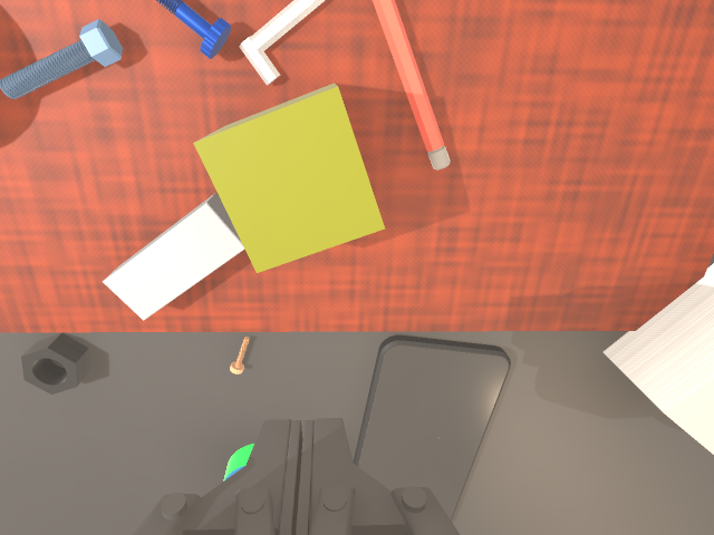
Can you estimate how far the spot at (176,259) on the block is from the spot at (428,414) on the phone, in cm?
roughly 15.9 centimeters
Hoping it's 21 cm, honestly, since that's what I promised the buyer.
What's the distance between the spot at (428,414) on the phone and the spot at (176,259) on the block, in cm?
Roughly 15.9 centimeters in a straight line.
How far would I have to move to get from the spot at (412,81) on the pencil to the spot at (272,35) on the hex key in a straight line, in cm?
Just about 5.6 centimeters.
